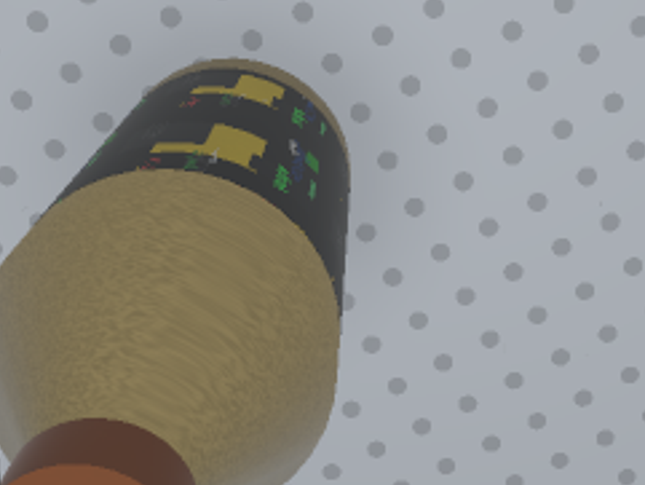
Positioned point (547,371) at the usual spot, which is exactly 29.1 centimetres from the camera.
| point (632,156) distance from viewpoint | 27 centimetres |
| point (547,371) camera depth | 29.1 centimetres |
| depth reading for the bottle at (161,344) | 15.2 centimetres |
